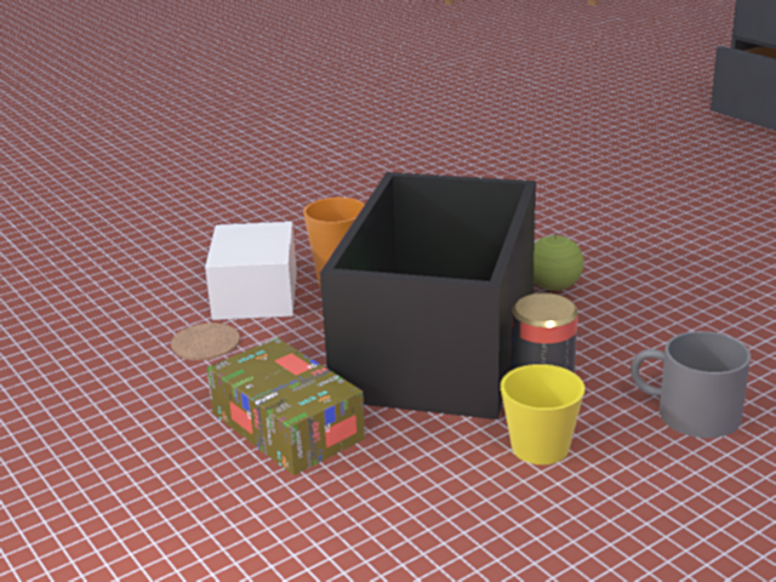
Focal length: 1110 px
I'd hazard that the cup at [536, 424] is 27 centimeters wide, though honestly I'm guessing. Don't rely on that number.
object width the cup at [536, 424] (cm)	7.3
